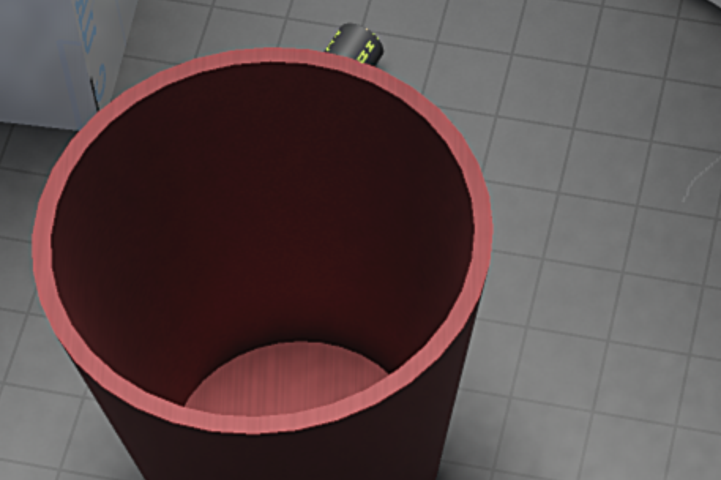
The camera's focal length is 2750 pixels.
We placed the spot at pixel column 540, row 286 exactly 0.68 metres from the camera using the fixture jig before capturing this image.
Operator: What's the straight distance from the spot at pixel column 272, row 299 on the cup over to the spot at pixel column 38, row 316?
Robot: approx. 0.064 metres
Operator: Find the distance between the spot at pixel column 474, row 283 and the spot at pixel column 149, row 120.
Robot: approx. 0.085 metres
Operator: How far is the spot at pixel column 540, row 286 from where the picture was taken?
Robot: 0.68 metres
